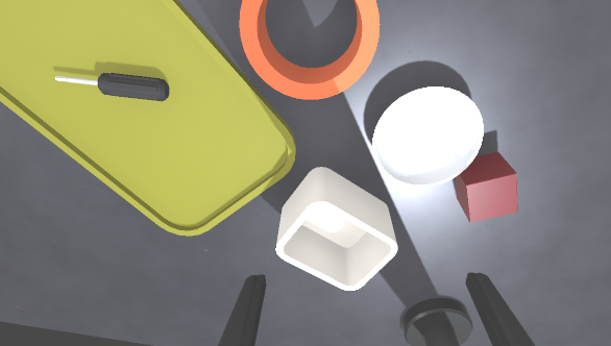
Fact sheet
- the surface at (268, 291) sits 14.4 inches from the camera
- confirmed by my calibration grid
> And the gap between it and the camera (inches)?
14.4 inches
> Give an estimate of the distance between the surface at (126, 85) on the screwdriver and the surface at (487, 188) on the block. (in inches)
Around 9.8 inches
